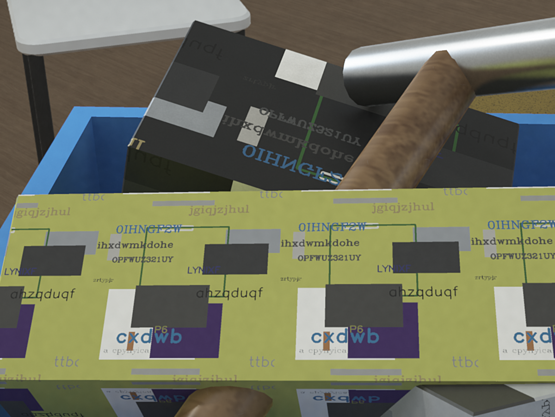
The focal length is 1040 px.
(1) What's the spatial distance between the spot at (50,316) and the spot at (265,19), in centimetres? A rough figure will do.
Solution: 302 cm
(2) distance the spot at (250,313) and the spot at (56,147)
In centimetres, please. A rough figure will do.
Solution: 22 cm
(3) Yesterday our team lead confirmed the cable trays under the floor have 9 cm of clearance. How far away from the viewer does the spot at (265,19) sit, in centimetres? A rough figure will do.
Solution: 330 cm
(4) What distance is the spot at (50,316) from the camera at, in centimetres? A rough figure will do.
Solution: 36 cm
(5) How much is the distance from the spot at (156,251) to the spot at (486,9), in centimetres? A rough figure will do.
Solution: 313 cm
